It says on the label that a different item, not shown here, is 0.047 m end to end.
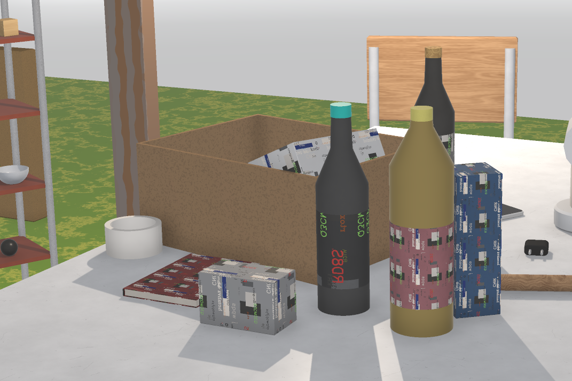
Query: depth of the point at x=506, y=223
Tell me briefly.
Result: Close to 2.38 m.
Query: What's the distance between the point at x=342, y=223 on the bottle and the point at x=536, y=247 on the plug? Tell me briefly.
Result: Somewhere around 0.43 m.
